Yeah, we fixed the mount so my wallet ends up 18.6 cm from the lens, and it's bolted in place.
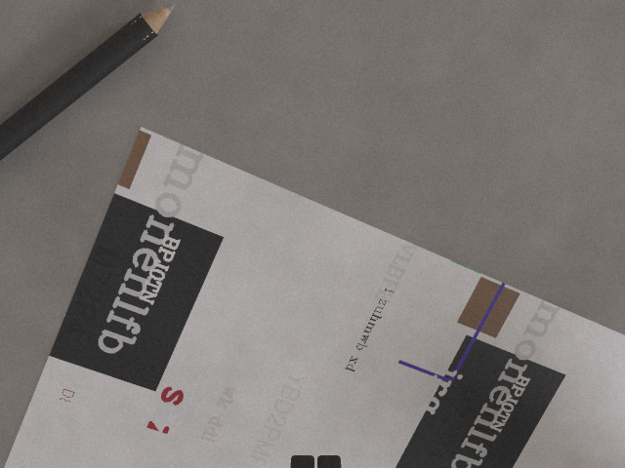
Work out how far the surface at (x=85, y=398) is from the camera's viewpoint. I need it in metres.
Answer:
0.254 m.
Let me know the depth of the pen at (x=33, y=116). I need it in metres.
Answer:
0.216 m.
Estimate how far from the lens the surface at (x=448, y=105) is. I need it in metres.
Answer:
0.242 m.
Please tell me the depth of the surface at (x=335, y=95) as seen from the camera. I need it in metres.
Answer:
0.236 m.
